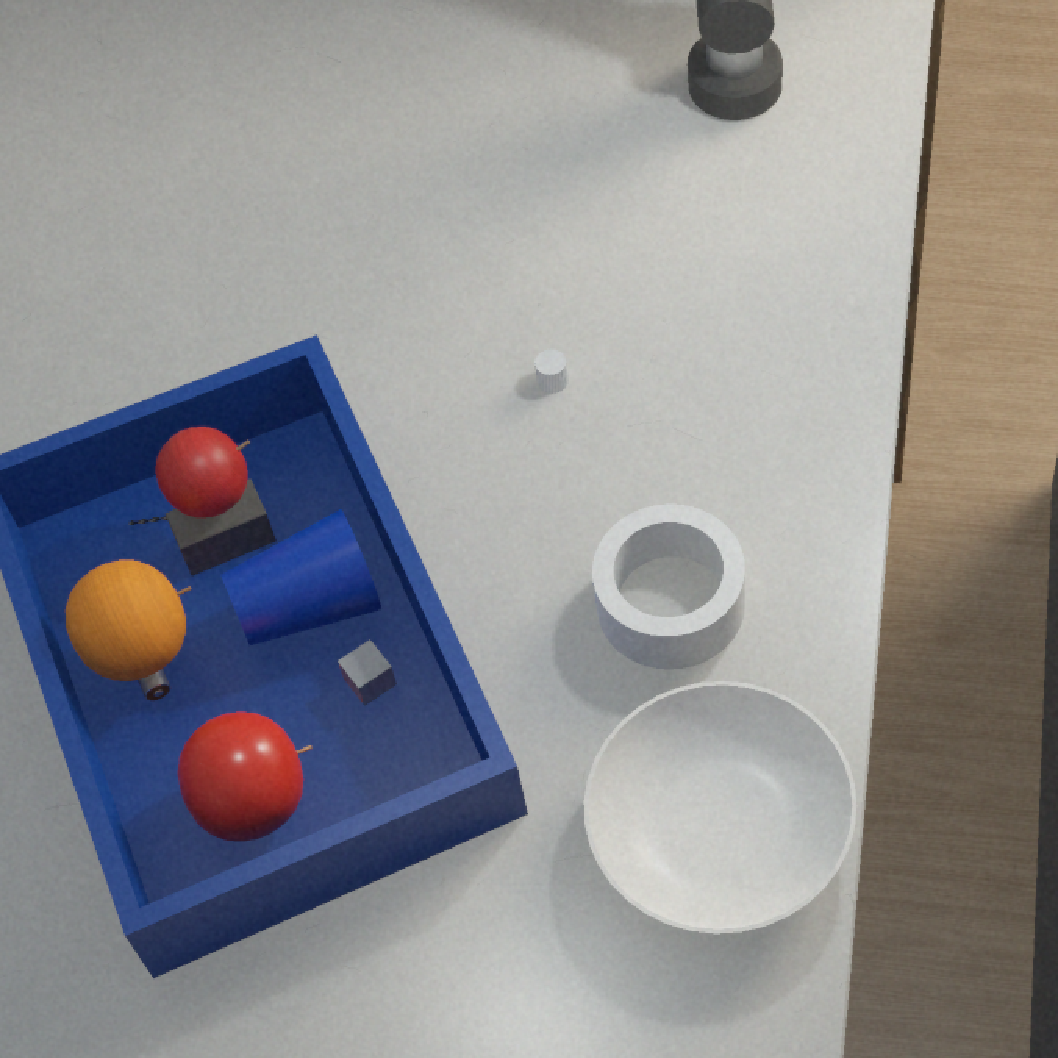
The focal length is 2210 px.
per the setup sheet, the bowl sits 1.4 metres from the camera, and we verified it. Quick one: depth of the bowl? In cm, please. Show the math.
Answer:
Distance = 140.0 cm (as stated)
No estimate is needed, so the answer is 140.0 cm.
